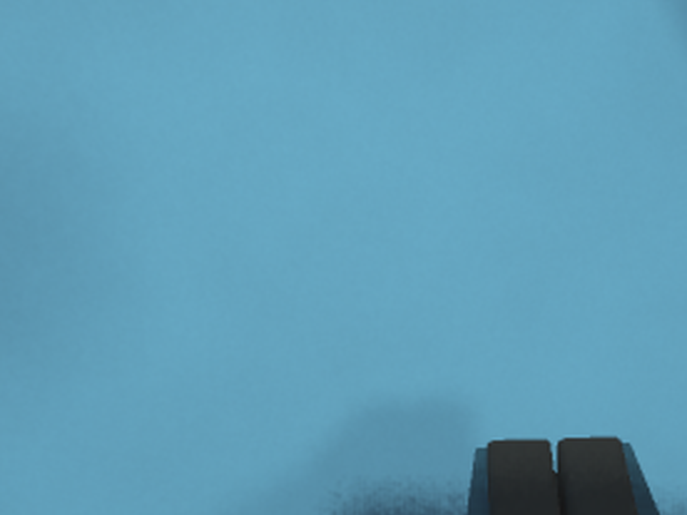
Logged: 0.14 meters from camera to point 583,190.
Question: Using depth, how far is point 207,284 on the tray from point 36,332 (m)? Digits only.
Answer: 0.02

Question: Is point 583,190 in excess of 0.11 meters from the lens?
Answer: Yes

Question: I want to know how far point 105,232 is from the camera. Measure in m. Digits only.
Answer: 0.14

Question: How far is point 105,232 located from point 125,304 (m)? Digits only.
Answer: 0.01

